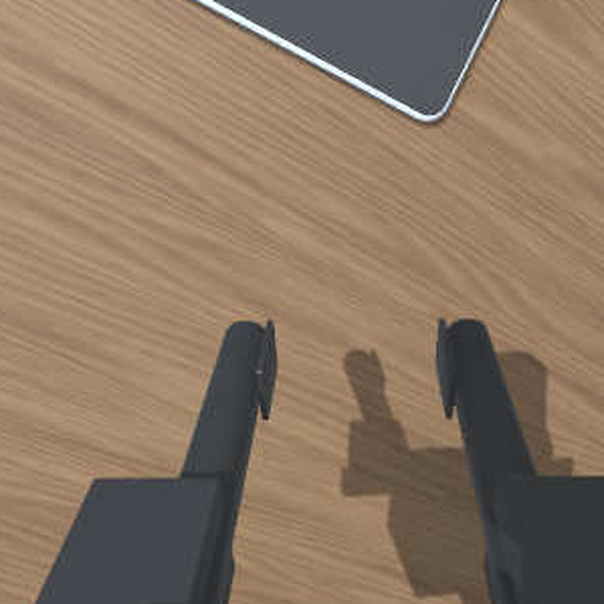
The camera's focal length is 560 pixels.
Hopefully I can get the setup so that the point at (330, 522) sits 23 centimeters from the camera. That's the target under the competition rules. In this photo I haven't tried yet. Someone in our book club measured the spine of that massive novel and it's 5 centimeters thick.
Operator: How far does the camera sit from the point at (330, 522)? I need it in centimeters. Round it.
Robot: 30 centimeters
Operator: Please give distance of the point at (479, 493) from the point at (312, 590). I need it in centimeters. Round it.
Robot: 24 centimeters
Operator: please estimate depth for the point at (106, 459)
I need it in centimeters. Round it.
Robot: 27 centimeters
